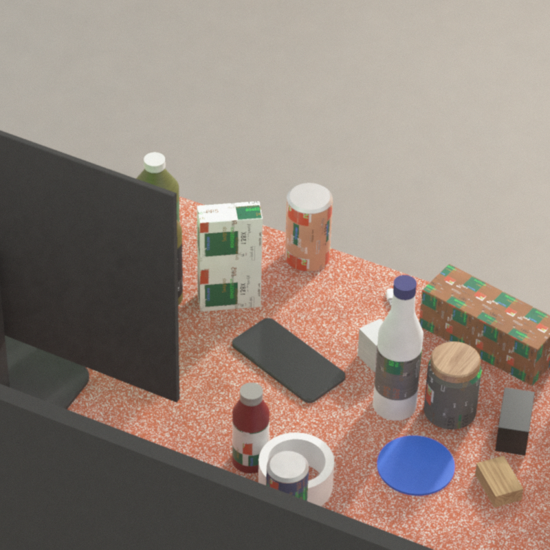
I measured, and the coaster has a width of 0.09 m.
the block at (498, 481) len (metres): 0.06
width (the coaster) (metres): 0.09
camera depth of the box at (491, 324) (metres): 2.55
